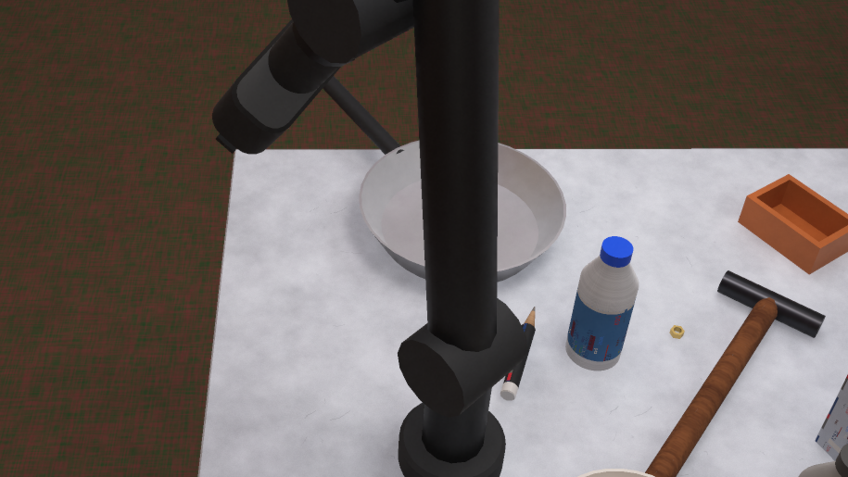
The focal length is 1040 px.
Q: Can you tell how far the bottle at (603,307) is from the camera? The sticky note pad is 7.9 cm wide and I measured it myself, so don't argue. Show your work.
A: Real span ≈ 5.6 cm
Opposite edges: (576, 296), (632, 310)
Apparent span = sqrt((632 - 576)^2 + (310 - 296)^2) = 58 px
Distance = focal length * real span / apparent span = 1040 * 5.6 / 58 = 100.4 cm
